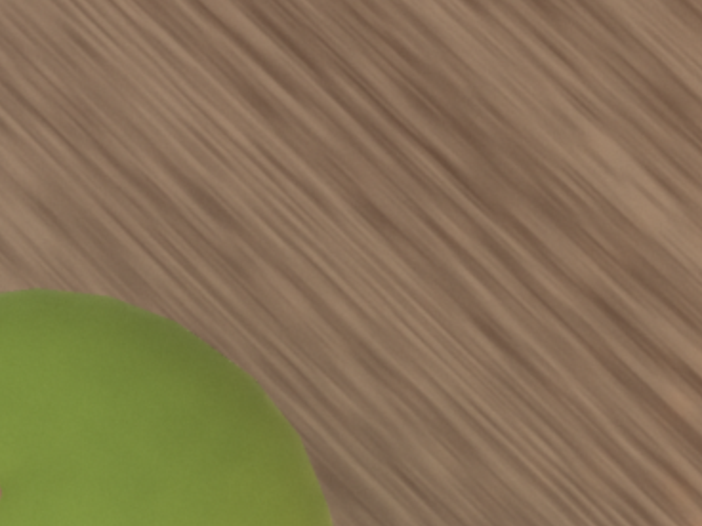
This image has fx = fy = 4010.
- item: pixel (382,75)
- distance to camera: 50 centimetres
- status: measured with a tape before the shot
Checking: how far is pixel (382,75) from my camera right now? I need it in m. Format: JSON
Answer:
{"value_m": 0.5}
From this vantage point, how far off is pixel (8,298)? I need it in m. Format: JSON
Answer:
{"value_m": 0.437}
